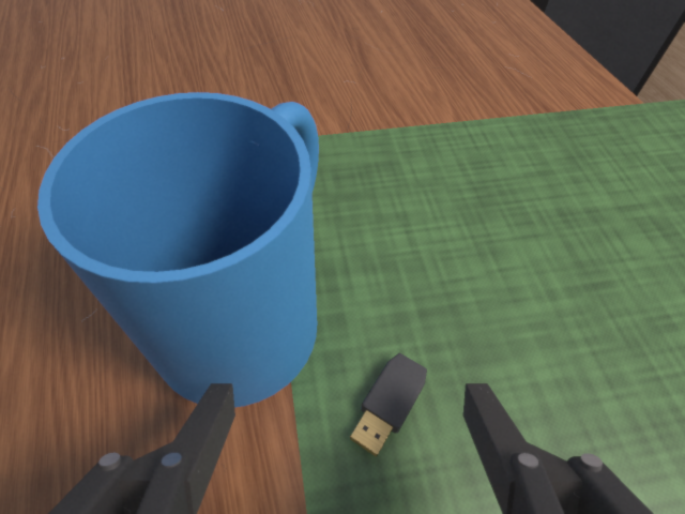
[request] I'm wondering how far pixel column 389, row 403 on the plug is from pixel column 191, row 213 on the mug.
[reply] 110 millimeters
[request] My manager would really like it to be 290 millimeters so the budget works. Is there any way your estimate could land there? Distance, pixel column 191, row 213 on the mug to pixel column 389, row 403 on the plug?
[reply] 110 millimeters
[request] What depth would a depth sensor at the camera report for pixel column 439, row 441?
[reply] 177 millimeters
